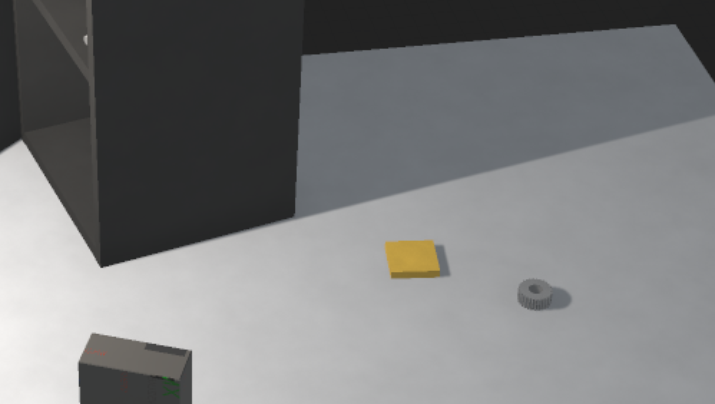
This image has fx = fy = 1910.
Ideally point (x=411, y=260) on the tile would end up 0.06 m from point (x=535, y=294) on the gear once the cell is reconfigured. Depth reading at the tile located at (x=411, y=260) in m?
1.94 m
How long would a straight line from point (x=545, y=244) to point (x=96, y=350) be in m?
0.58 m
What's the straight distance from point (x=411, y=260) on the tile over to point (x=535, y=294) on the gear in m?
0.13 m
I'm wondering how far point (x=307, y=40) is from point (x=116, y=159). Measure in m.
2.05 m
